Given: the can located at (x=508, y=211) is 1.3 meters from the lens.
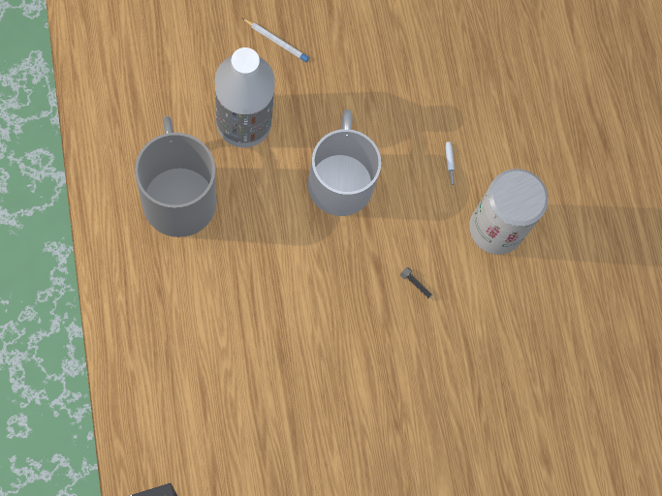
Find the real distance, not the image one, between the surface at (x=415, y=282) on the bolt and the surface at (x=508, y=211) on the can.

0.15 meters

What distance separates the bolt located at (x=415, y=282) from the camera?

1.39 meters

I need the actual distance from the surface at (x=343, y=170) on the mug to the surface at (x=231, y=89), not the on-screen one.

0.19 meters

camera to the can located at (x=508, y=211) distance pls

1.3 meters

